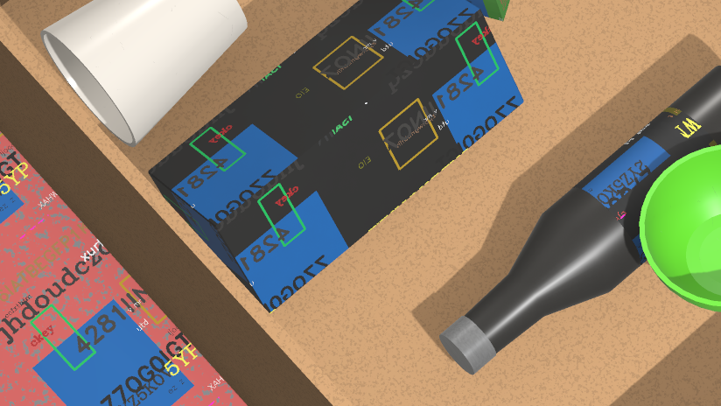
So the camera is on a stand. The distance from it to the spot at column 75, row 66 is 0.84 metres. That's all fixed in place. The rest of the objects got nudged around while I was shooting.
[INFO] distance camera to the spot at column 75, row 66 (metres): 0.84
